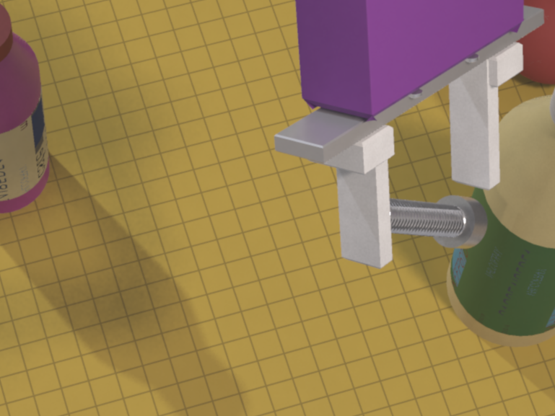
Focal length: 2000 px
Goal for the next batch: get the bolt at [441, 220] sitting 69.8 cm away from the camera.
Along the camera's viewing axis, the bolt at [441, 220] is 69 cm out.
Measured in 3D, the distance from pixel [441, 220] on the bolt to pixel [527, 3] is 36.4 cm.
